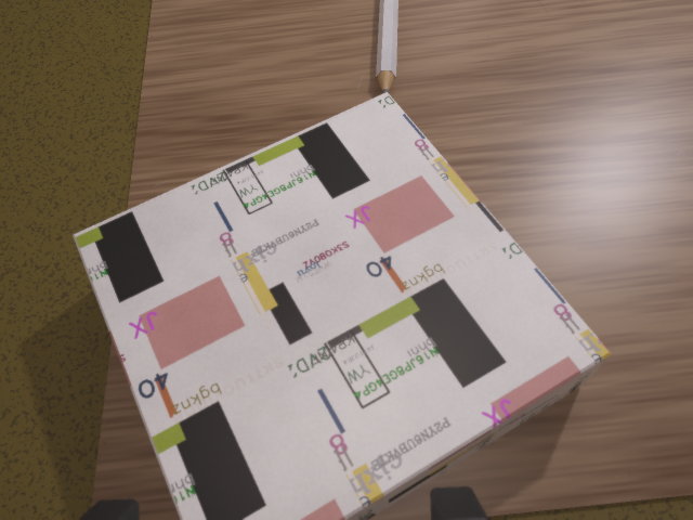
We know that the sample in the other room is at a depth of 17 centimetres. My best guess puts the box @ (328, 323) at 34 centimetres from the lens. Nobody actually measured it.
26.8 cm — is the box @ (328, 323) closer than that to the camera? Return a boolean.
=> true
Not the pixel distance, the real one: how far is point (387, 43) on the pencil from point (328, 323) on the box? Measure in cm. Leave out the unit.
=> 15.9
